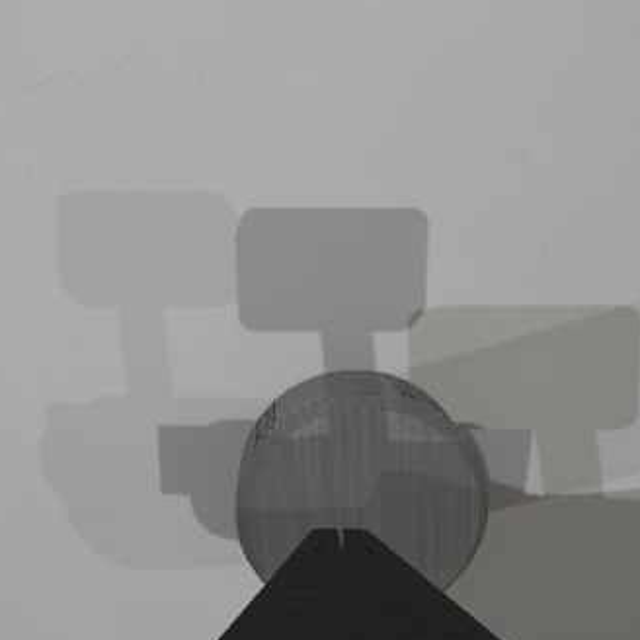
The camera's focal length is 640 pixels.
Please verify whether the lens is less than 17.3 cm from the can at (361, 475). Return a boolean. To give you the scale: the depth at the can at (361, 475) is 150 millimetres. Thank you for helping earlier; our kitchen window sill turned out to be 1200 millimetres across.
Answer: True.
